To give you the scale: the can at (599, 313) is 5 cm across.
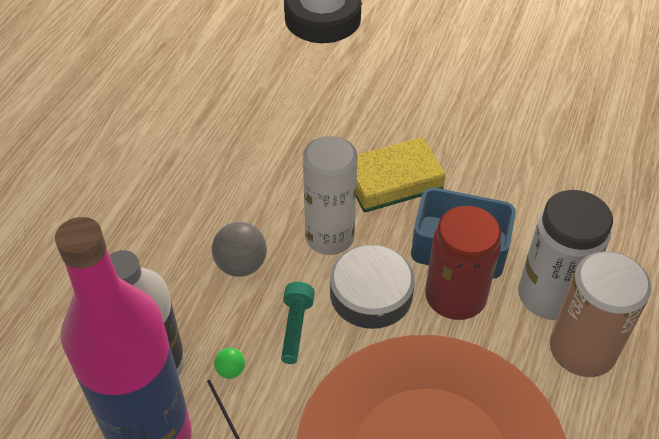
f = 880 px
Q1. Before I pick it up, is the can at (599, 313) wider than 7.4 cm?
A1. no

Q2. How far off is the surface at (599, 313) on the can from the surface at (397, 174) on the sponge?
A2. 23.1 cm

